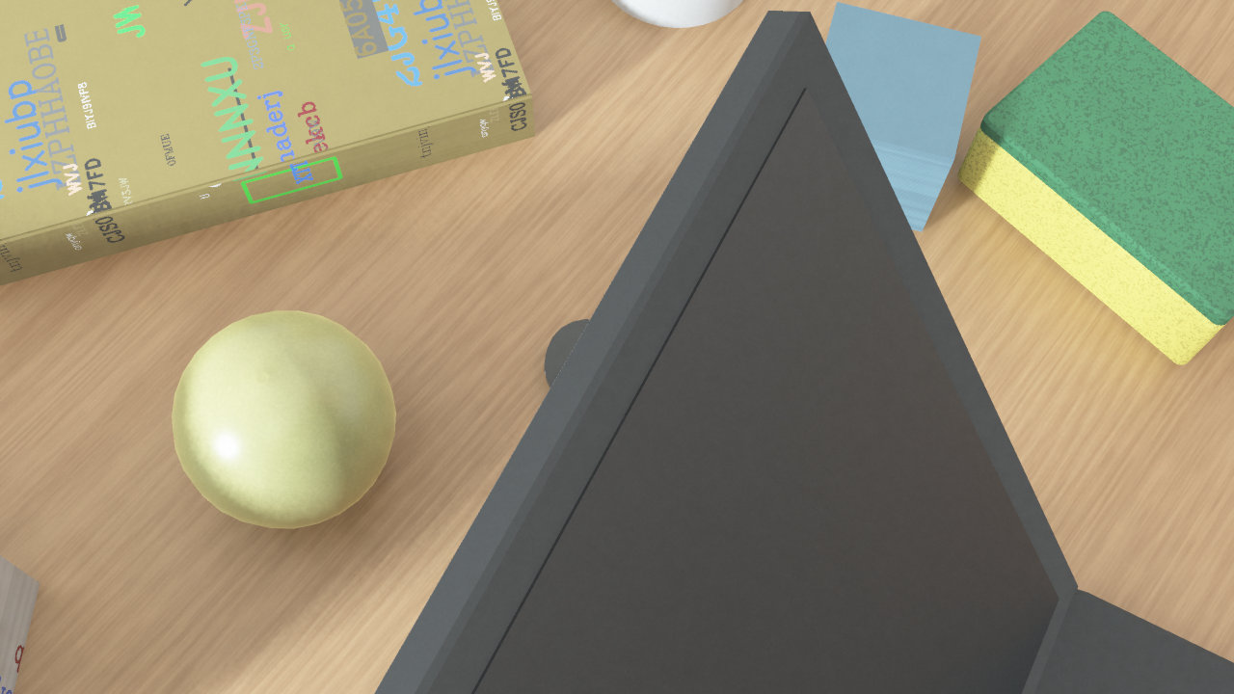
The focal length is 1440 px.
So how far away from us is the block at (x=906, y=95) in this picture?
15.8 in.
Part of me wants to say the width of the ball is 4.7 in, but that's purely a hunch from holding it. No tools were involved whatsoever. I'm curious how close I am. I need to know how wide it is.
2.2 in.
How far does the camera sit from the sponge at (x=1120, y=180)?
15.7 in.
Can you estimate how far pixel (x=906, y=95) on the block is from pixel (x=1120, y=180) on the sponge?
2.5 in.
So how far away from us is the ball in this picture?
13.7 in.
